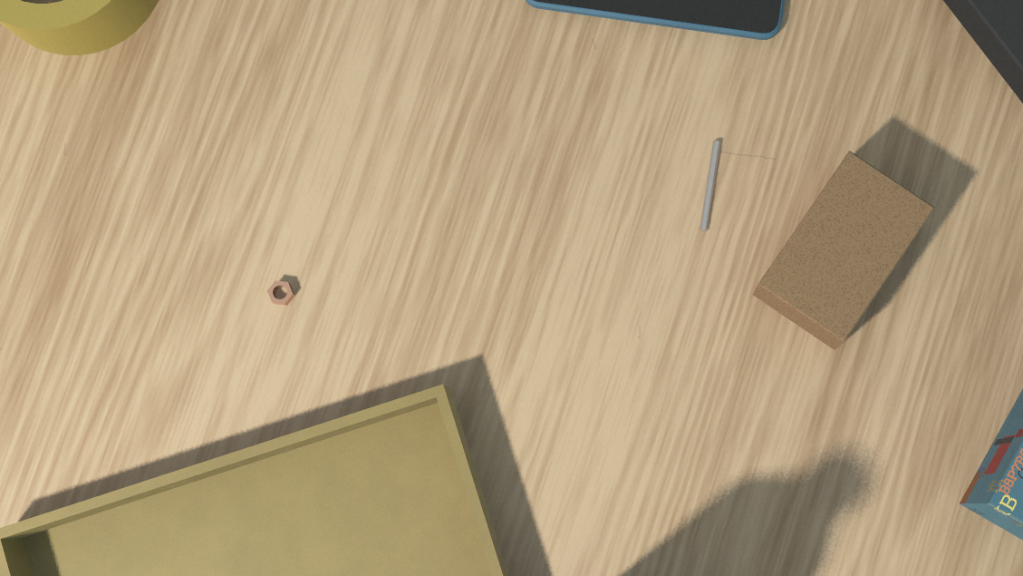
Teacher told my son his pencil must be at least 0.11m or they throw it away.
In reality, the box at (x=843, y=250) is 0.056m wide.
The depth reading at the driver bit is 0.867m.
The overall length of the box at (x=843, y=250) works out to 0.095m.
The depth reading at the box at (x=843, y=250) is 0.824m.
